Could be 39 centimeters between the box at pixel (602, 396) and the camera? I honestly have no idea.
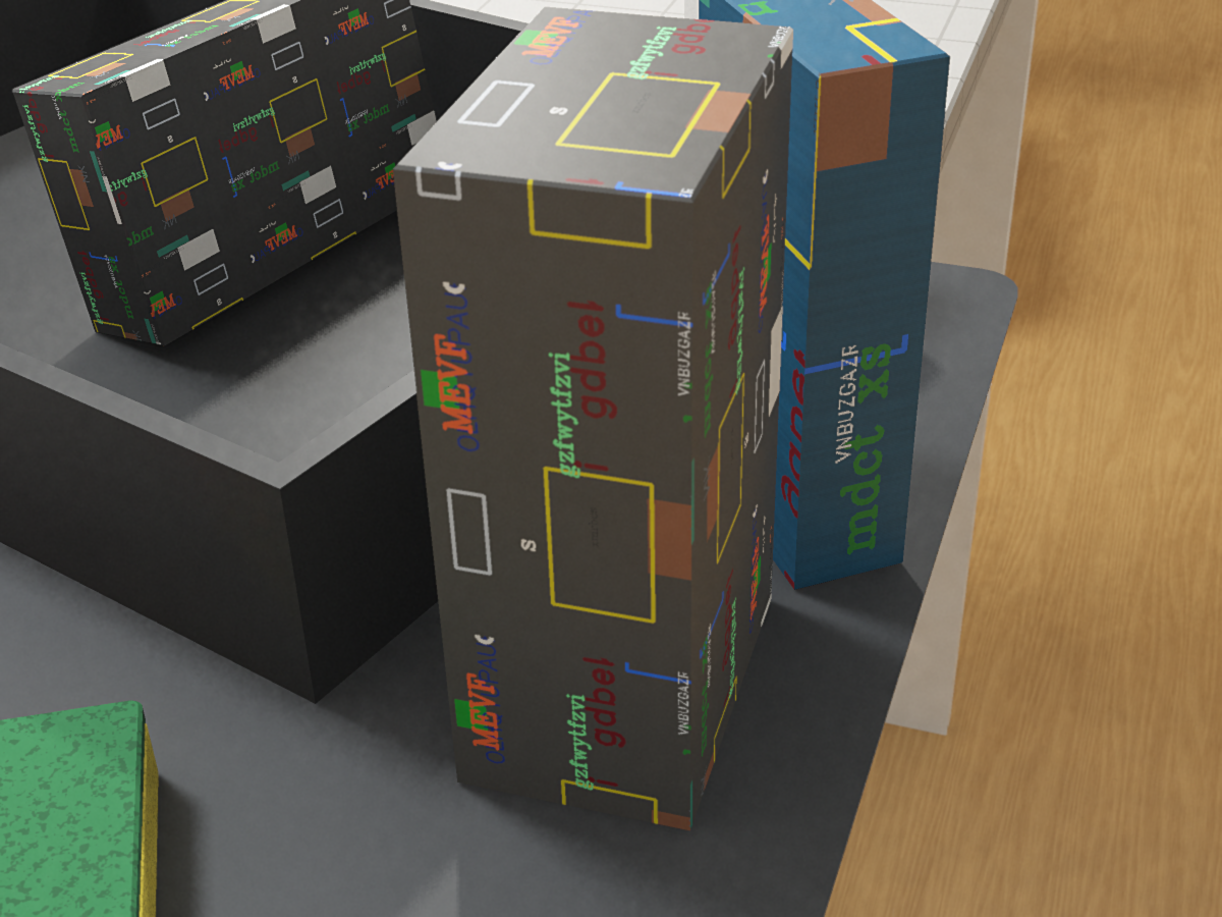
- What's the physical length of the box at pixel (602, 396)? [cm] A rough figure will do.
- 20 centimeters
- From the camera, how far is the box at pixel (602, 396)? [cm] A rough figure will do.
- 37 centimeters
